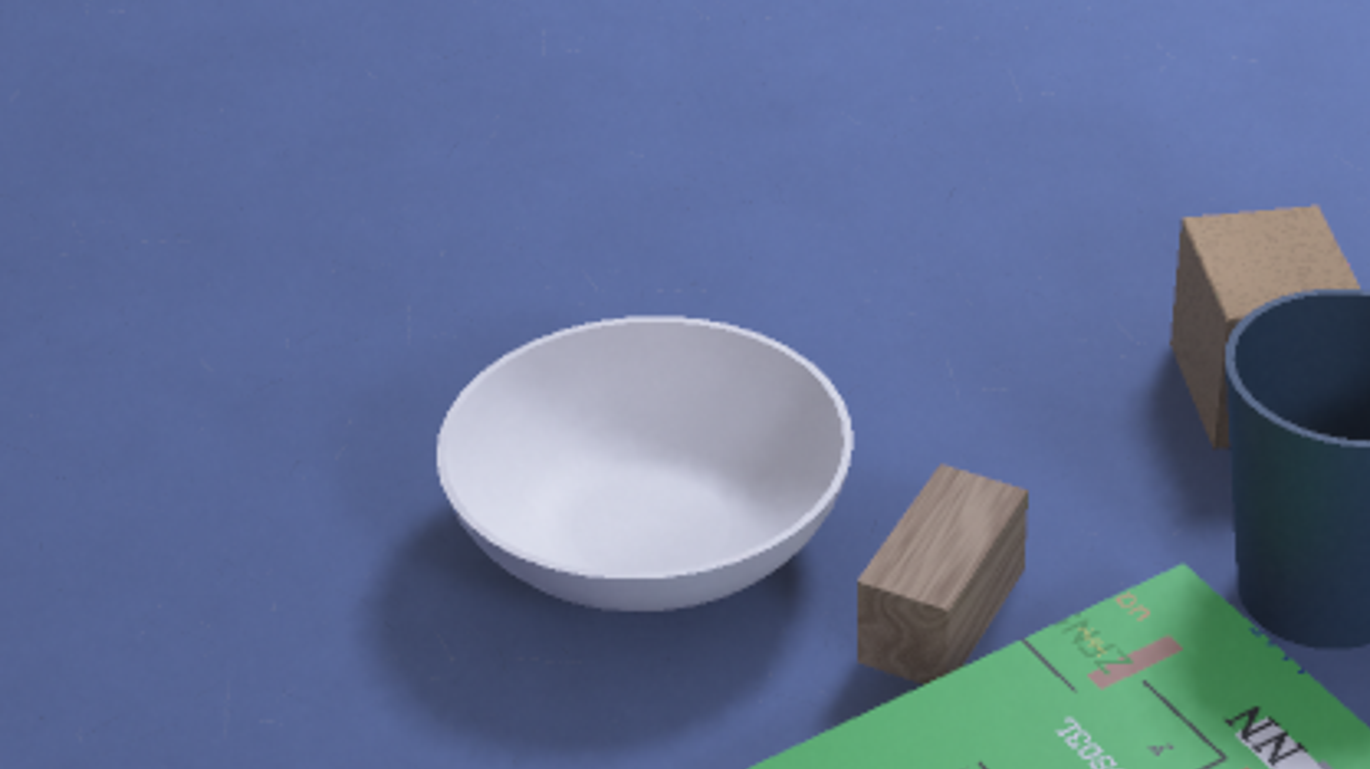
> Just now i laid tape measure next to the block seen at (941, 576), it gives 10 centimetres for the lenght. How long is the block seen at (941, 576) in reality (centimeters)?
10 centimetres.
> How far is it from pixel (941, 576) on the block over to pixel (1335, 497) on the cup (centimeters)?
Roughly 17 centimetres.
